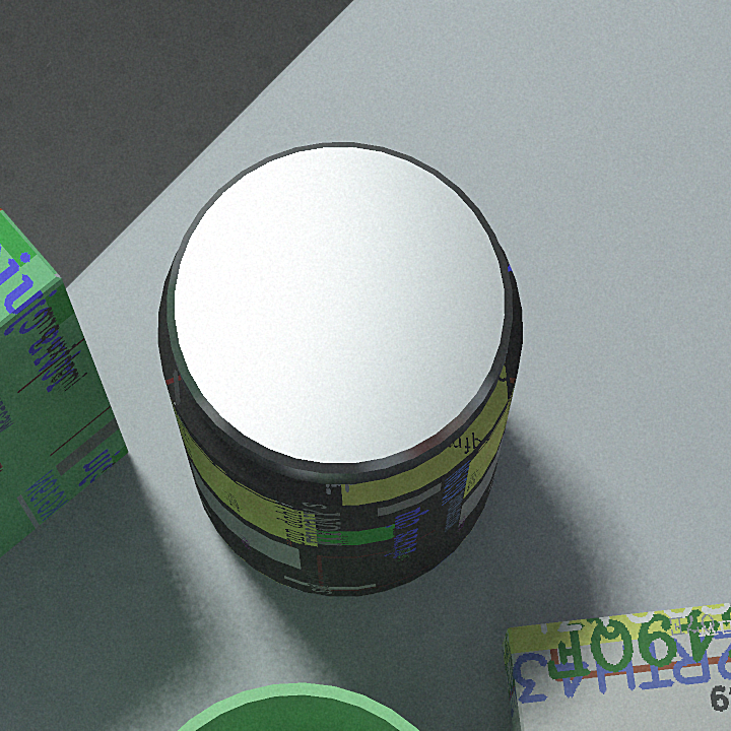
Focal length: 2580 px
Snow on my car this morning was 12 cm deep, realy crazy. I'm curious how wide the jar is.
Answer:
8.4 cm.
